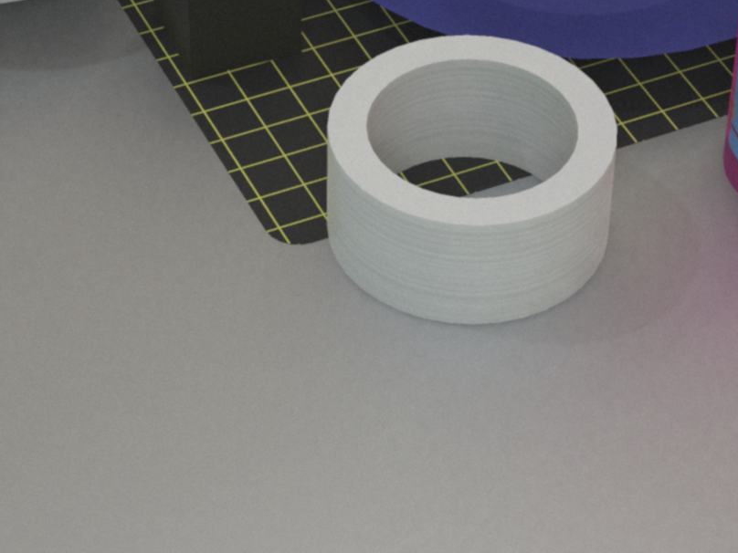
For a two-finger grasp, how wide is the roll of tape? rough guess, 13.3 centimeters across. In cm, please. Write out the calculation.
Depth ≈ 103.8 cm
Endpoints: (327, 179), (612, 179)
Apparent size = 612 − 327 = 285 px
Focal length ≈ 2920 px
Actual size = depth × apparent size / focal length = 103.8 × 285 / 2920 = 10.1 cm
